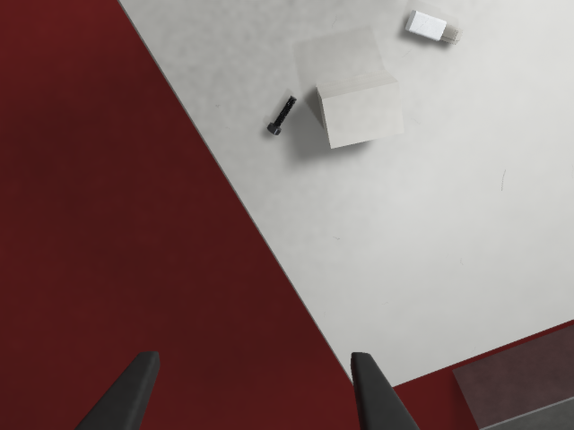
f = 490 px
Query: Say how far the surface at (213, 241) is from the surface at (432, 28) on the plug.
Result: 47 inches
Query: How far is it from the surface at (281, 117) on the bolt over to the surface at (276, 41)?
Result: 2.3 inches
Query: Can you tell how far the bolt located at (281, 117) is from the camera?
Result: 15.6 inches
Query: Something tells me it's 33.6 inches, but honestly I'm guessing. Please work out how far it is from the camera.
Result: 15.6 inches
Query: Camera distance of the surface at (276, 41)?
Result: 14.8 inches
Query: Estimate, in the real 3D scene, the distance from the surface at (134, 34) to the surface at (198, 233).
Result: 22.8 inches
